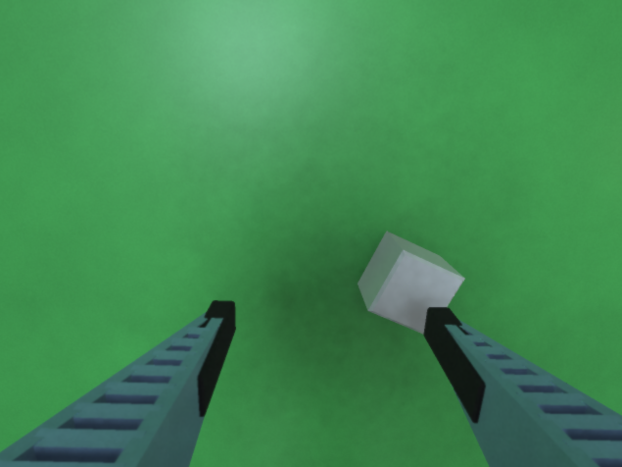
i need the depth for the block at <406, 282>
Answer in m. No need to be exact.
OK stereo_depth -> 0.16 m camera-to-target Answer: The camera is 0.16 m from the block at <406, 282>.
